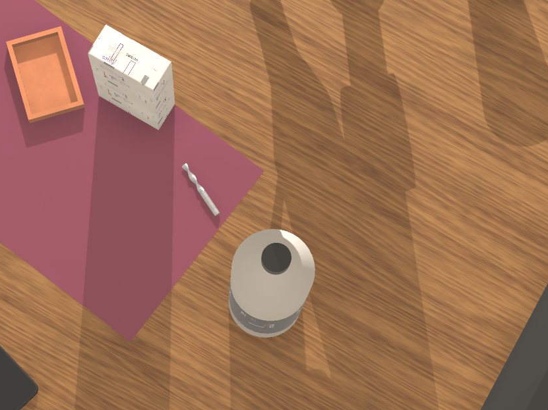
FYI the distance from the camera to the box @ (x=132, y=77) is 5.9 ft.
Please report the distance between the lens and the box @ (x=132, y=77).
5.9 ft
